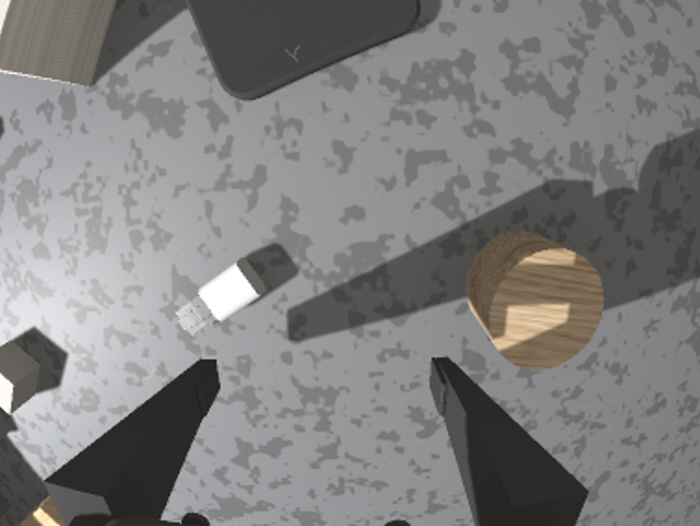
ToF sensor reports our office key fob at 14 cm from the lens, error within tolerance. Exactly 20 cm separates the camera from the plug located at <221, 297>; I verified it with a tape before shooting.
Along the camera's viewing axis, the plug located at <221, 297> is 20 cm out.
